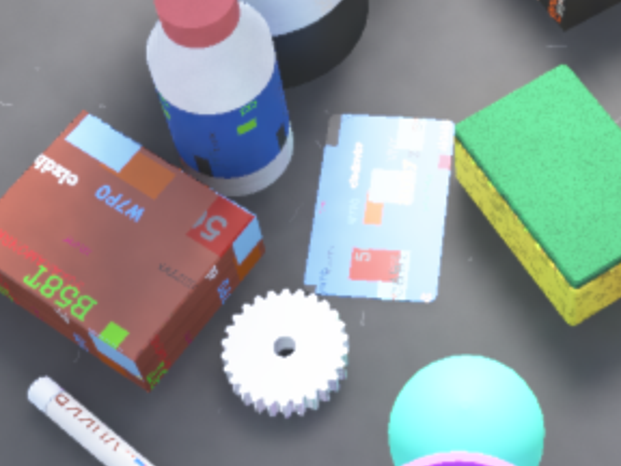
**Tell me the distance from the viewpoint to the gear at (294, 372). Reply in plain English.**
I'd say 24 inches.

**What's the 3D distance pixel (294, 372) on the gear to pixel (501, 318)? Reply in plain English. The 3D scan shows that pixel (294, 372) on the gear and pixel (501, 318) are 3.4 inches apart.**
It's 3.4 inches.

